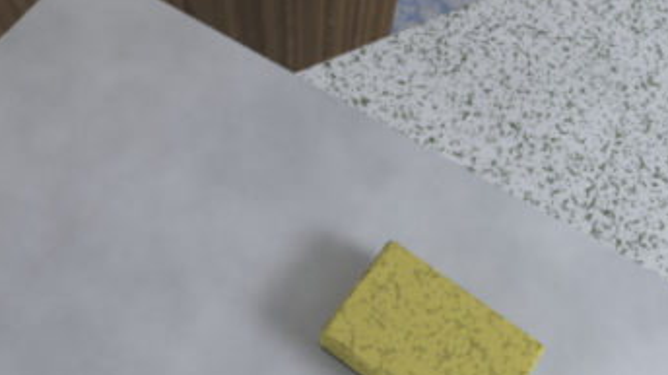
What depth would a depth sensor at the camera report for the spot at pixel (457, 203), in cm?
38.3 cm
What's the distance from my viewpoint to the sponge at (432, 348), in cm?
31.7 cm
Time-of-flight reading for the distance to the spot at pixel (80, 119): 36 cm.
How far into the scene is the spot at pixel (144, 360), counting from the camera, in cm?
31.1 cm
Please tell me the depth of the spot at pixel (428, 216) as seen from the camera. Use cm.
34.6 cm
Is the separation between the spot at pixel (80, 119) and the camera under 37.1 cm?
yep
